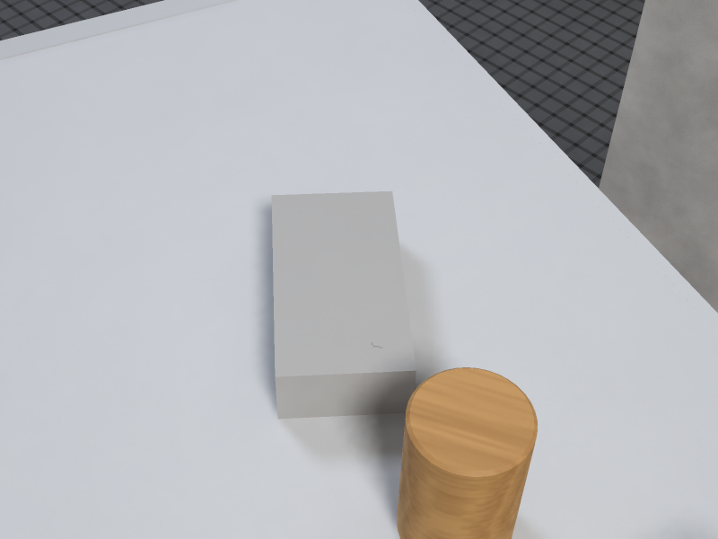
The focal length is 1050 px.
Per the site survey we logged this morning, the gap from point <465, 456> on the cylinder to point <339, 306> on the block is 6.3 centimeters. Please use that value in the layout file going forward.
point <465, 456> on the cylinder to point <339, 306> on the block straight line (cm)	6.3
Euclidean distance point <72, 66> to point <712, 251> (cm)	66.3
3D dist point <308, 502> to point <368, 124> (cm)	12.6
